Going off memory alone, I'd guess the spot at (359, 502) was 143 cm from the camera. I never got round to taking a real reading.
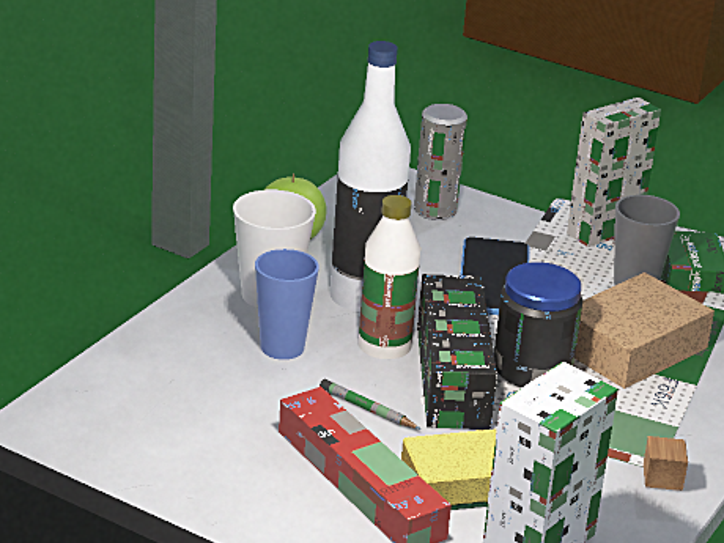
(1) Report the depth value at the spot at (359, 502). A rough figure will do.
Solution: approx. 177 cm
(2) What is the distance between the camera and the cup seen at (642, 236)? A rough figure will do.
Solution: approx. 210 cm
